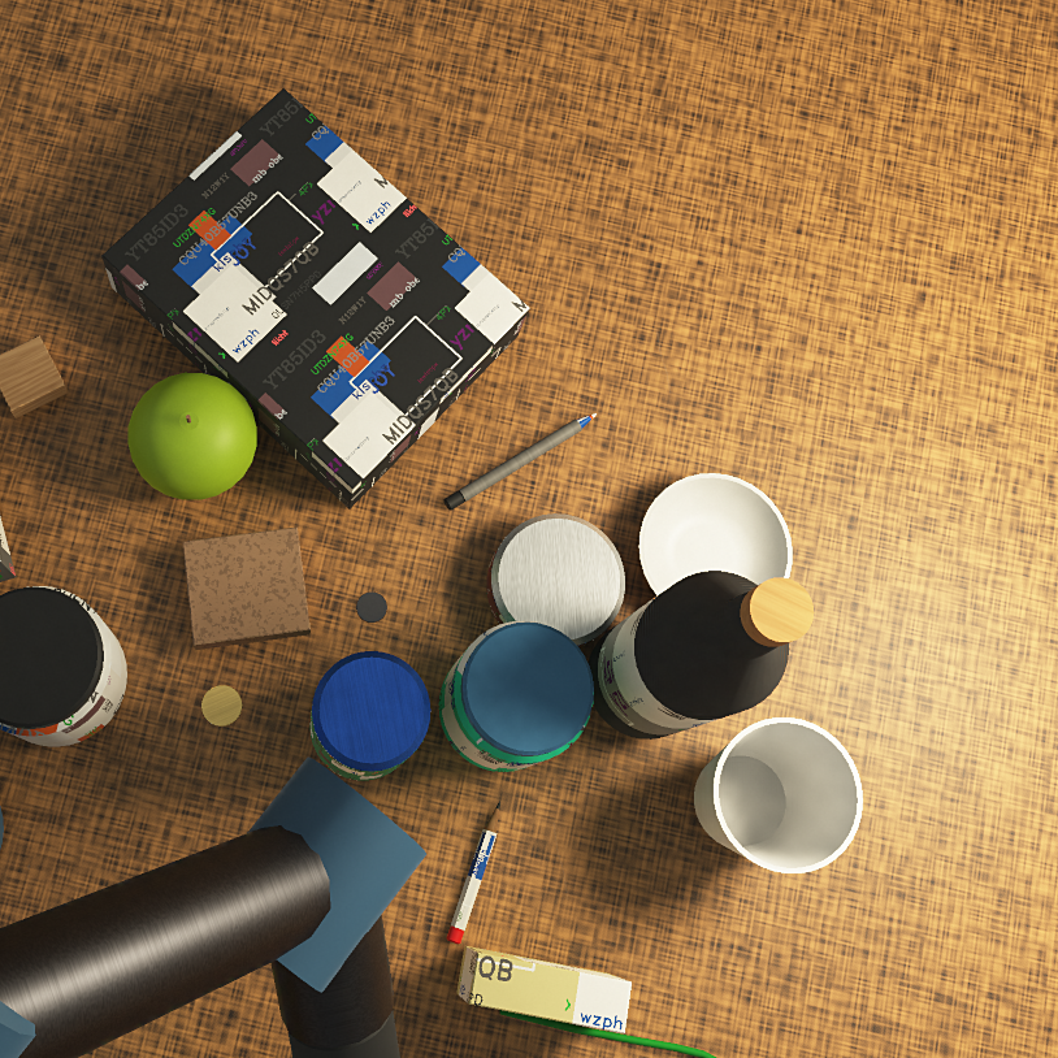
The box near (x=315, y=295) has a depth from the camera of 1.018m.
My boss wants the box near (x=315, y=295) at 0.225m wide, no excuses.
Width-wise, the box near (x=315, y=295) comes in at 0.222m.
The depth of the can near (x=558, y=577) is 1.007m.
